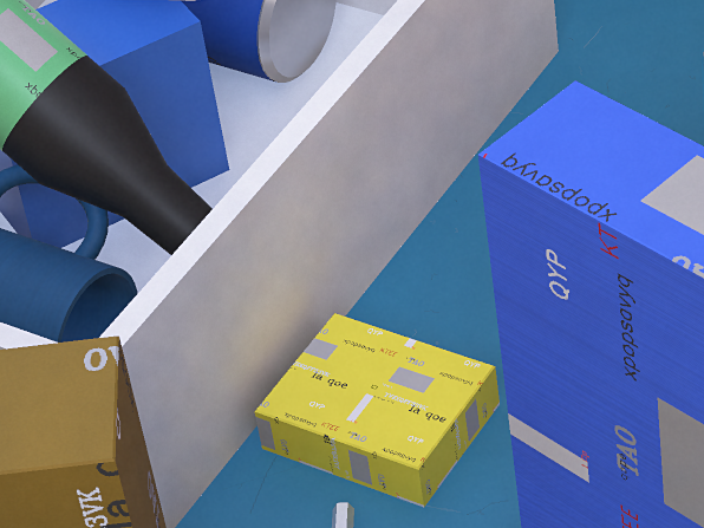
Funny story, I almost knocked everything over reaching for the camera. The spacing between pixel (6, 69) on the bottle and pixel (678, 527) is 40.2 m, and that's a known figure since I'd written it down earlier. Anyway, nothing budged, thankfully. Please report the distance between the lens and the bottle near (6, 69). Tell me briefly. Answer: Somewhere near 126.1 centimeters.
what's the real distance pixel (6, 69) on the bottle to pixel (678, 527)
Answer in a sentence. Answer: I think there's been a mix-up: it looks like 40.2 centimeters, not 40.2 m.
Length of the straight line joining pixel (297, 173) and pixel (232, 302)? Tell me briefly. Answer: Somewhere around 6.8 centimeters.
